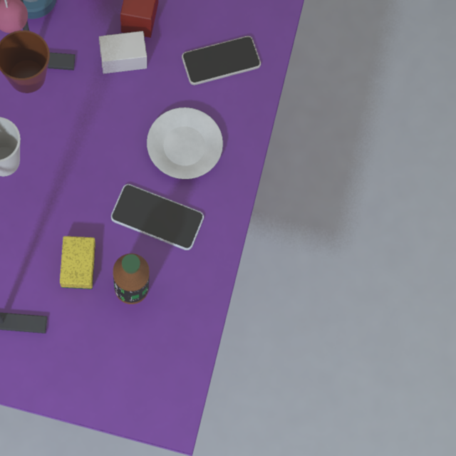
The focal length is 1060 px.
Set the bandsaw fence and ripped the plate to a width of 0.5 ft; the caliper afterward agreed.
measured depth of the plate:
7.2 ft
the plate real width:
0.5 ft
